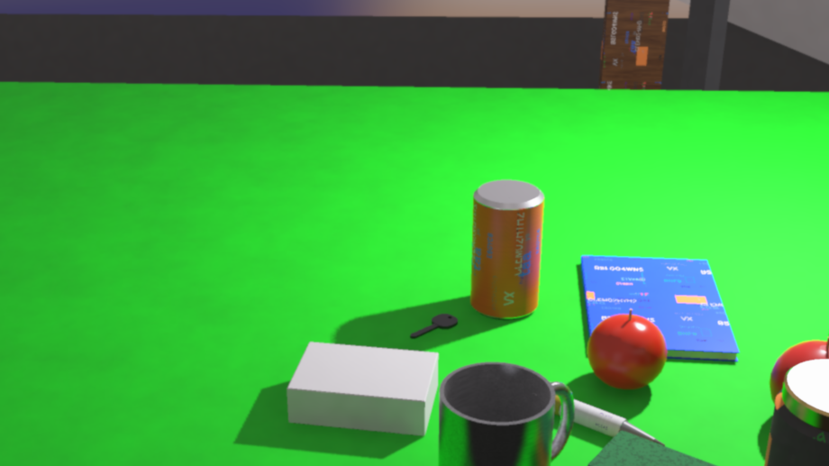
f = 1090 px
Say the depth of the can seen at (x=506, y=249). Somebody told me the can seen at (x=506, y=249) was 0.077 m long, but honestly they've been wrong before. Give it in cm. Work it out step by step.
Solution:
Physical size ≈ 13.2 cm
Endpoints: (504, 319), (509, 181)
Apparent size = √((509 - 504)² + (319 - 181)²) = 138 px
Distance from the camera = focal length · physical size / apparent size = 1090 · 13.2 / 138 = 104.3 cm
